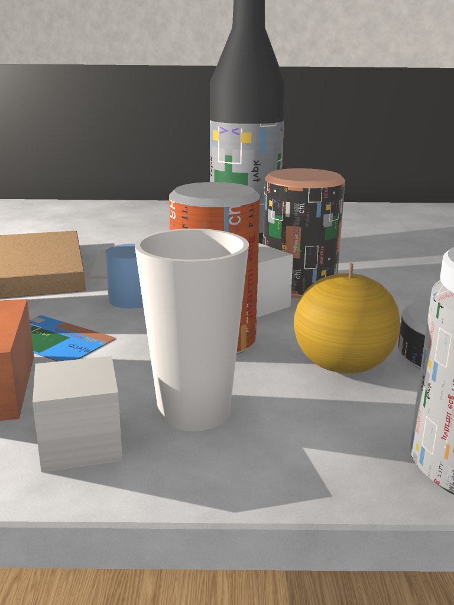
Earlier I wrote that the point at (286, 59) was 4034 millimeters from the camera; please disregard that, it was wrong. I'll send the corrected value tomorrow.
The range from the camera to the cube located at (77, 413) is 334 millimeters.
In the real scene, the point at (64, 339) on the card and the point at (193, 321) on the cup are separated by 189 millimeters, point to point.
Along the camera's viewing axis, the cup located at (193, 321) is 345 millimeters out.
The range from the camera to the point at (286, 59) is 3659 millimeters.
